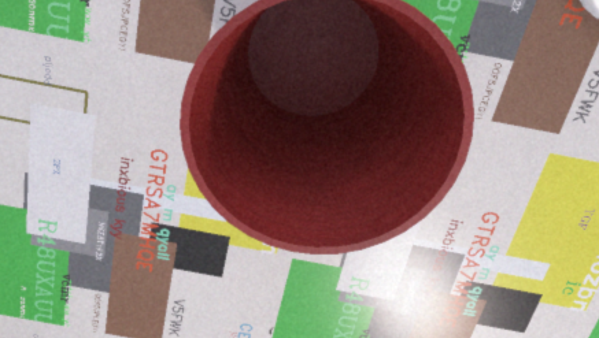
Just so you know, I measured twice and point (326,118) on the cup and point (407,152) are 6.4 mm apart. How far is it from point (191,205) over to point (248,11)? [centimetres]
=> About 15.6 cm, straight-line.
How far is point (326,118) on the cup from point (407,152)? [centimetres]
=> About 6.4 cm, going by the photo. Is 6.4 mm a typo?
